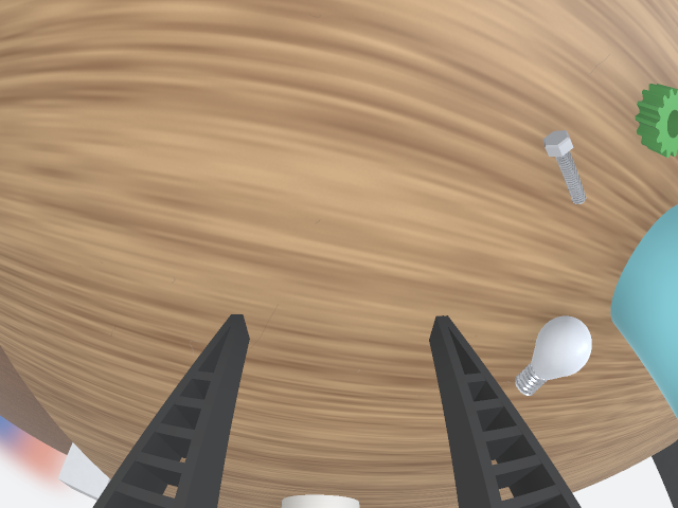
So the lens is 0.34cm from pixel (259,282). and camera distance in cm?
About 11.7cm, going by the photo. Is 0.34cm a typo?
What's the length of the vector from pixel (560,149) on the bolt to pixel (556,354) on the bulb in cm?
They're about 8.8cm apart.
